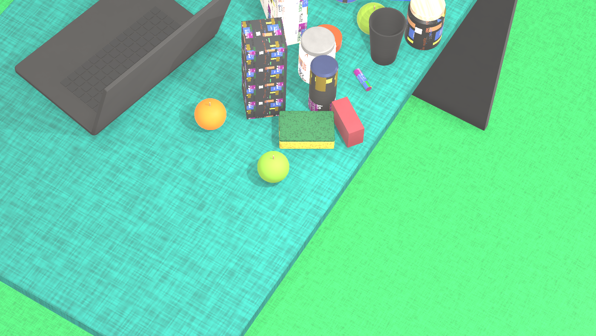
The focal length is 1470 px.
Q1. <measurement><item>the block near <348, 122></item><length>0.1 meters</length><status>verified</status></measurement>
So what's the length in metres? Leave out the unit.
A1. 0.1

